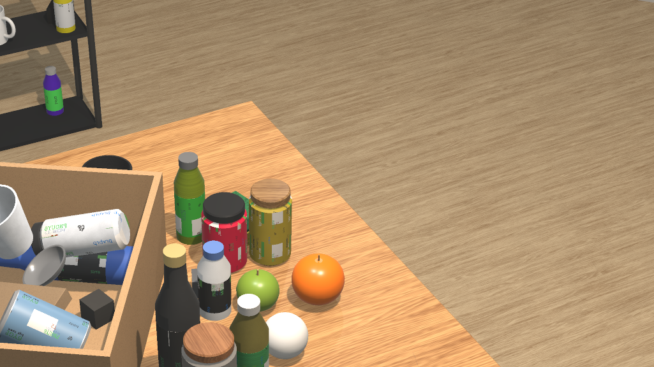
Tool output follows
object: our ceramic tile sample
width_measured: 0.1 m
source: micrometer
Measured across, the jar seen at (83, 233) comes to 0.06 m.
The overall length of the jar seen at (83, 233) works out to 0.14 m.
